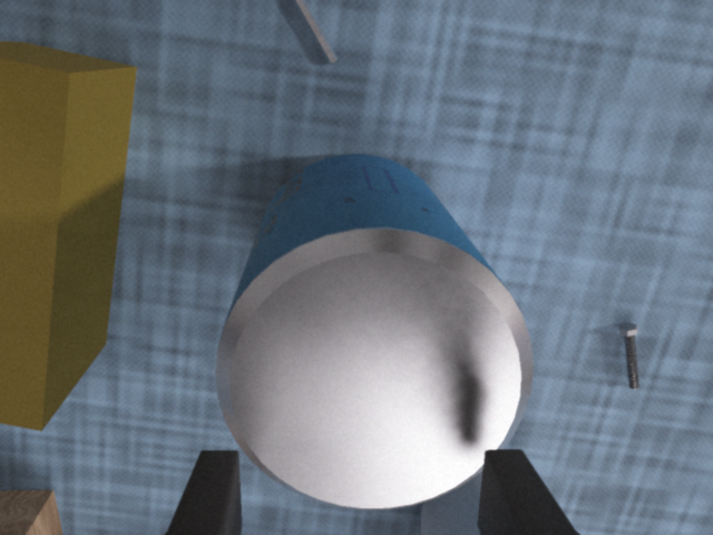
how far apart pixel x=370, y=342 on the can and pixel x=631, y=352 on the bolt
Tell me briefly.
It comes to 16.5 centimetres.
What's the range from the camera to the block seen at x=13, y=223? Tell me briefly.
Roughly 17.3 centimetres from the viewpoint.
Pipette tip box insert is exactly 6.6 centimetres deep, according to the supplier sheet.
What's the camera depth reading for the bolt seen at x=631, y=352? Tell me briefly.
26.2 centimetres, roughly.
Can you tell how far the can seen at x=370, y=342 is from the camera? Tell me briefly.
Somewhere near 13.9 centimetres.
